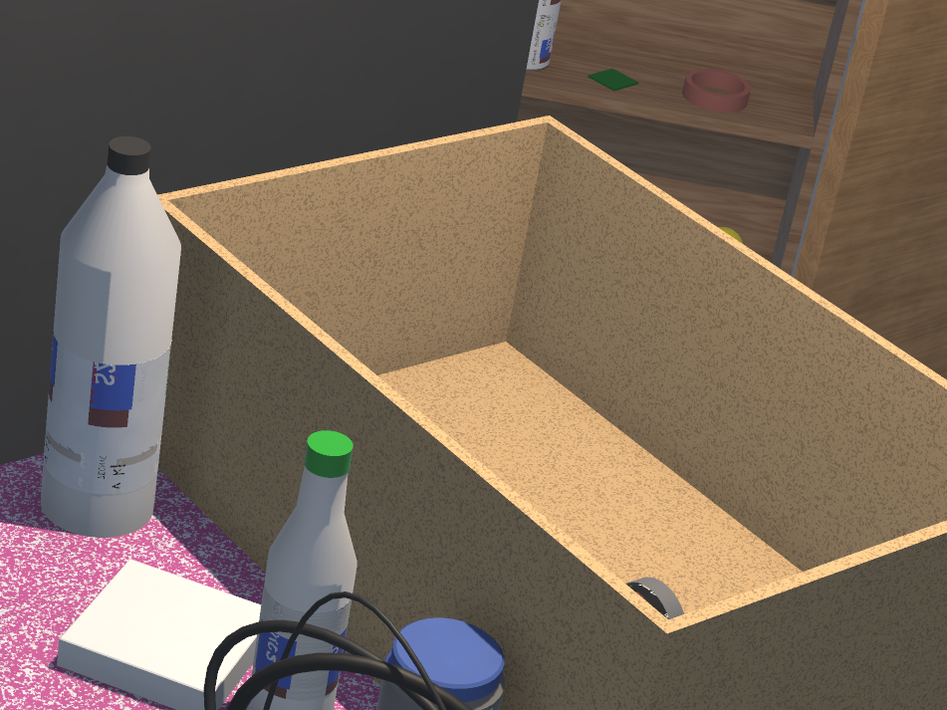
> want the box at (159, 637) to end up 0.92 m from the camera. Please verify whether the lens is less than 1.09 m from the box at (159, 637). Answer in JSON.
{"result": false}
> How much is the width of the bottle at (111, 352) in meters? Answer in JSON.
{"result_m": 0.09}
